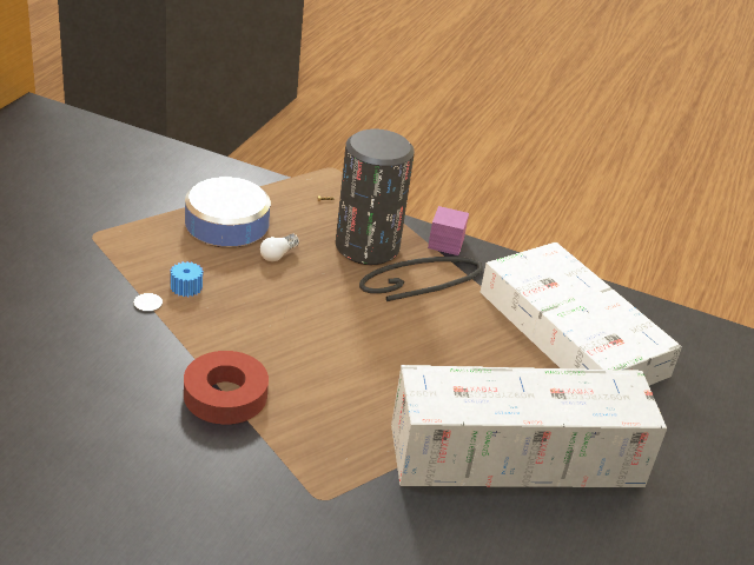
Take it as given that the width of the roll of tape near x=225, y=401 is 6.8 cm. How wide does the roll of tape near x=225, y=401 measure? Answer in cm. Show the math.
Actual span ≈ 6.8 cm (from the question)
Answer: 6.8 cm
